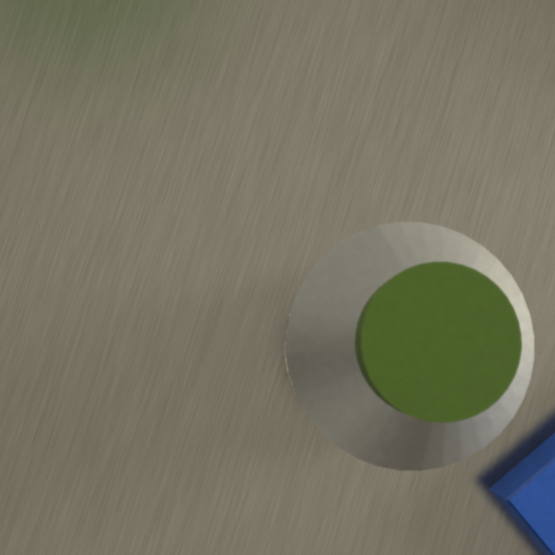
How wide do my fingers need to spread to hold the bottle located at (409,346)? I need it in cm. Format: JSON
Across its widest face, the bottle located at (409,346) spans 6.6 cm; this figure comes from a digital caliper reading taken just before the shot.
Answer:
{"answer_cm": 6.6}
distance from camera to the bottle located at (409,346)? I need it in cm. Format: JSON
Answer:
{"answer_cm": 18.7}
